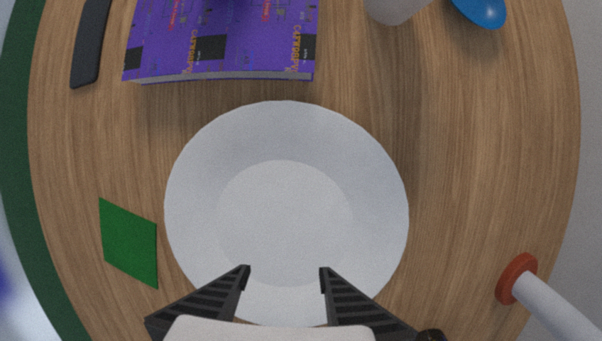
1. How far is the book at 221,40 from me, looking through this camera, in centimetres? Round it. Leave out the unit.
16
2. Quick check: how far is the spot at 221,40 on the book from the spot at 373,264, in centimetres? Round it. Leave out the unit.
25
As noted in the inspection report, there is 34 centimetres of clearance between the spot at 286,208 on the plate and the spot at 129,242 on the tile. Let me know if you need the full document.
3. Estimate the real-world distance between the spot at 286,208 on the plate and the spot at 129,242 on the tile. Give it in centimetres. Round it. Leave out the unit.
34
